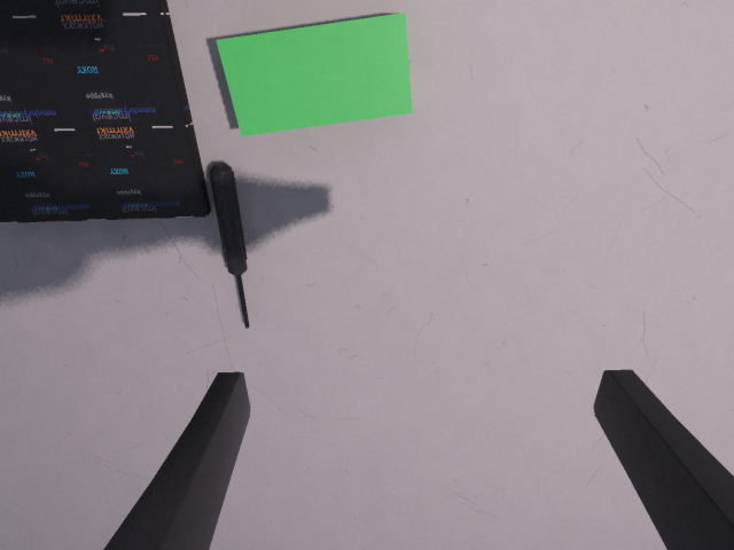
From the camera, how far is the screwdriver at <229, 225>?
25.8 centimetres
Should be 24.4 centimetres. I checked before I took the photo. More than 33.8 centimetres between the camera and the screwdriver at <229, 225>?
no
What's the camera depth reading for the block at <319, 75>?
19.8 centimetres
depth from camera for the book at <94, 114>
21.6 centimetres
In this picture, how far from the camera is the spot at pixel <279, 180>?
24.4 centimetres
